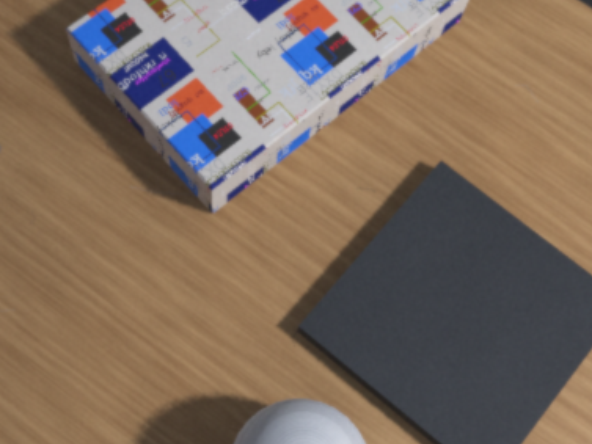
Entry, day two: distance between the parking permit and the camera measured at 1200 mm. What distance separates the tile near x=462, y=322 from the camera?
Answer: 325 mm.
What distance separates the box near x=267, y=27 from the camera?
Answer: 341 mm.
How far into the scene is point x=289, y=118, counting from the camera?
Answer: 329 mm.
